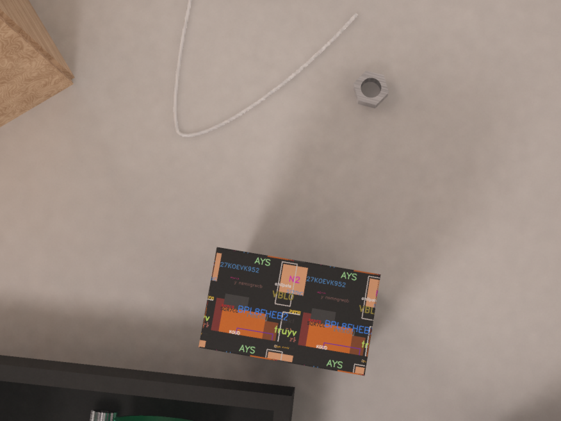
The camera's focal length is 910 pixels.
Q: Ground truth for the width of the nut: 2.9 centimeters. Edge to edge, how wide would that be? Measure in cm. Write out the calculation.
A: Actual size ~ 2.9 cm (your figure)
There's nothing to calculate: the width is 2.9 cm.
